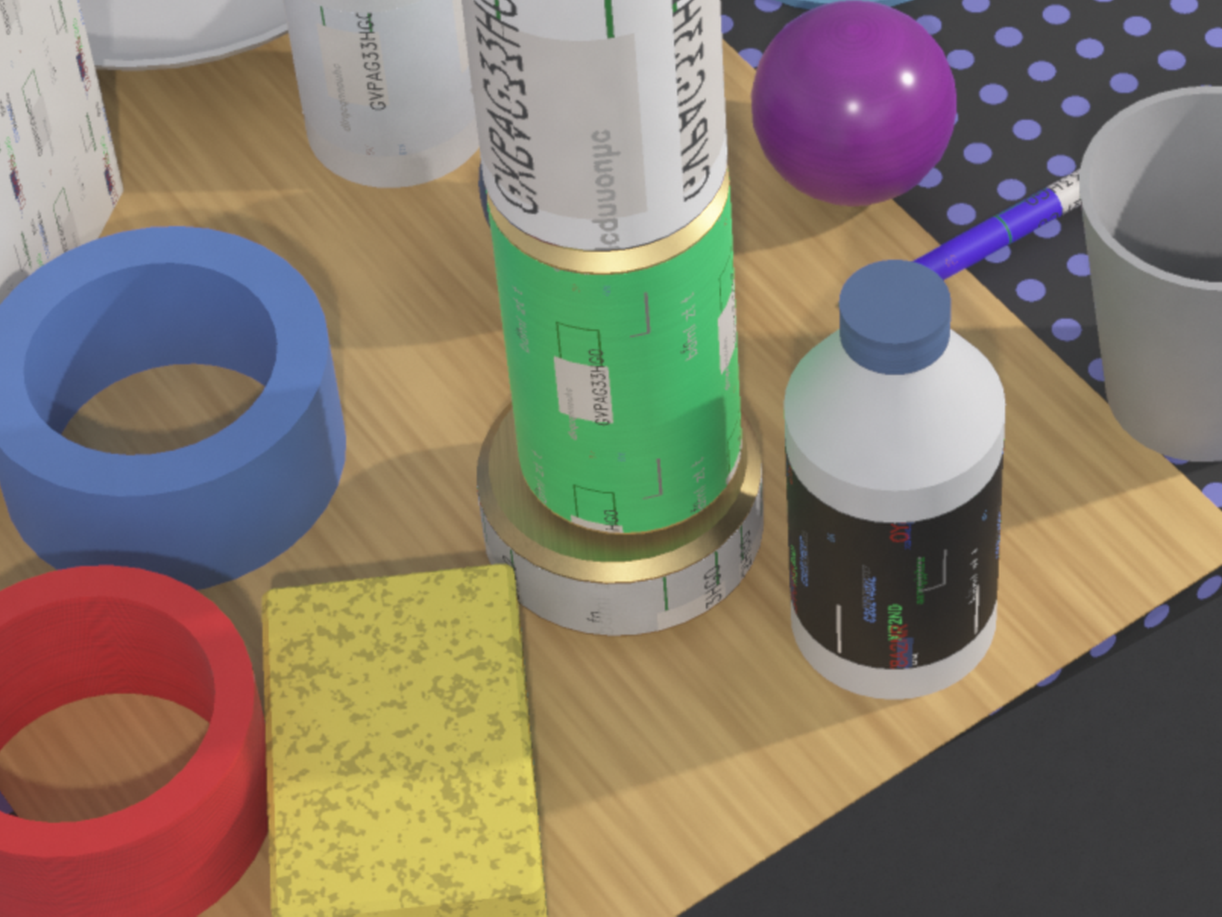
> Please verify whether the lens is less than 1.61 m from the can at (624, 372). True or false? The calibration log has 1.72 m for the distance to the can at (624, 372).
False.
